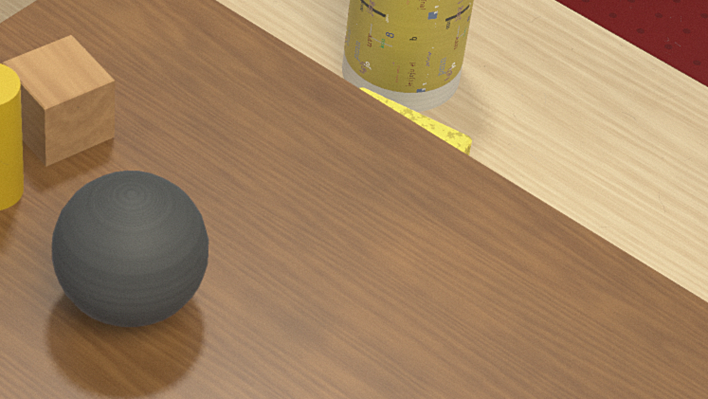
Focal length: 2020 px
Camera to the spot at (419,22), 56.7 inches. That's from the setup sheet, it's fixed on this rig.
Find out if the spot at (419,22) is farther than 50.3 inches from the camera Yes.
